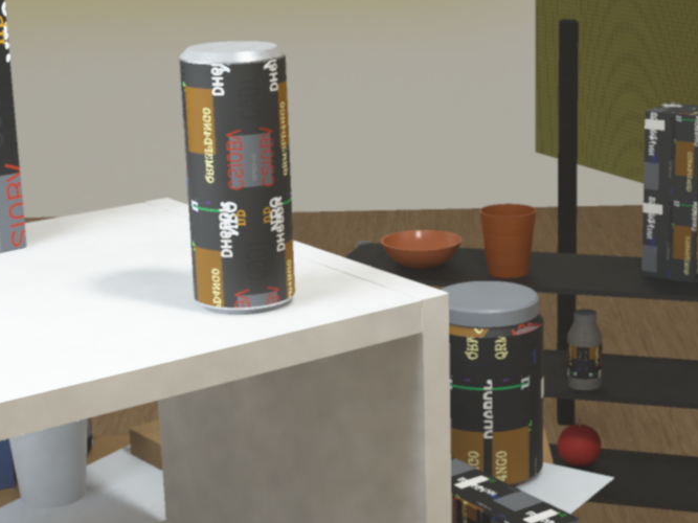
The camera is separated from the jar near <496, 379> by 1151 millimetres.
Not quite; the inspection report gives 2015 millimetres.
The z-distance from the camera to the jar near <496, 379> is 2015 millimetres.
